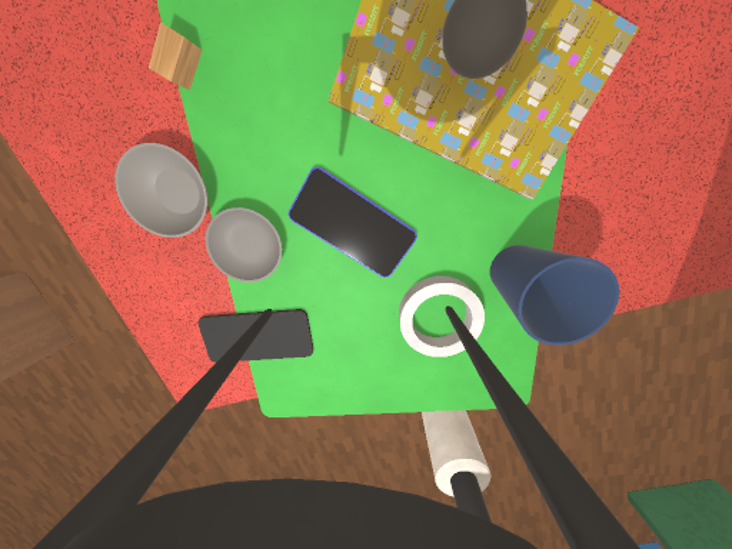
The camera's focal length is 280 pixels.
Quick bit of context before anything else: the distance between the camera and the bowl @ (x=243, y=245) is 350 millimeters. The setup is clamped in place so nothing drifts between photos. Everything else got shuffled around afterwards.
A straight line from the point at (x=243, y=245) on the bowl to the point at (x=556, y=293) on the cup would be 378 millimeters long.
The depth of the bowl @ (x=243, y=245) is 350 millimeters.
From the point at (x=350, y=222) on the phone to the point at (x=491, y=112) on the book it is 187 millimeters.
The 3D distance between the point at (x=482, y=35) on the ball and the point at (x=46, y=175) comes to 491 millimeters.
